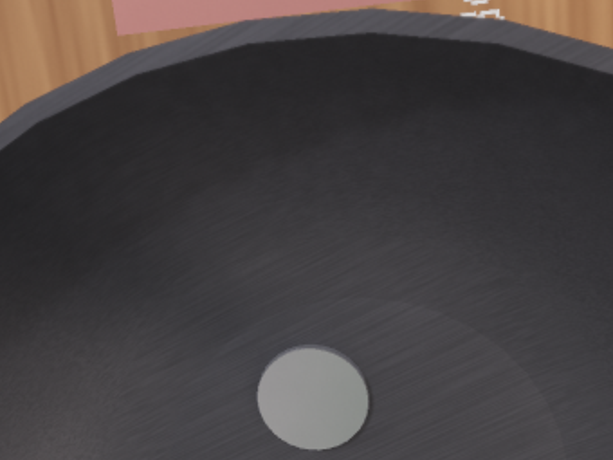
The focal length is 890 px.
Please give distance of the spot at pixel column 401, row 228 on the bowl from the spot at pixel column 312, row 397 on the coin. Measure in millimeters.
38 mm
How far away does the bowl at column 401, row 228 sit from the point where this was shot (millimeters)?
161 mm
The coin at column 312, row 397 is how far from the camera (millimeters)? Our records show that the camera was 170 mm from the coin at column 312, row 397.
170 mm
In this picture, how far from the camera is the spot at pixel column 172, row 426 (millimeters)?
177 mm
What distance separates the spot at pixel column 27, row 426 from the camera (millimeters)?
168 mm
